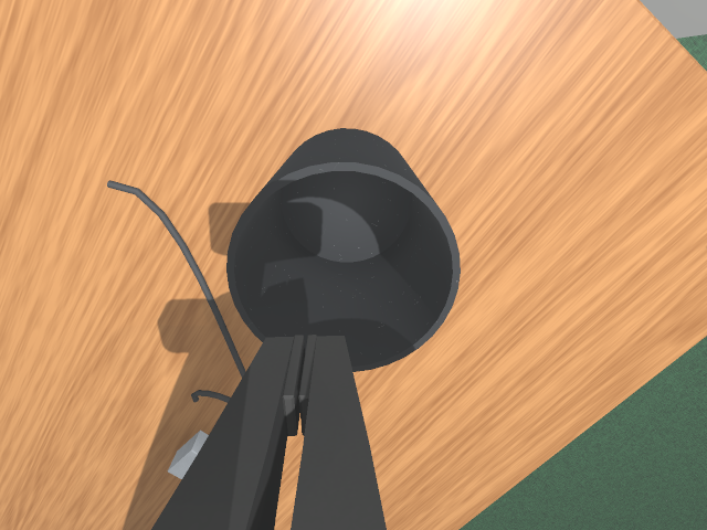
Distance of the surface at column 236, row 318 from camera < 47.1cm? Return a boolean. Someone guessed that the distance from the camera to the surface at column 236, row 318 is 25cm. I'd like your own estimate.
true
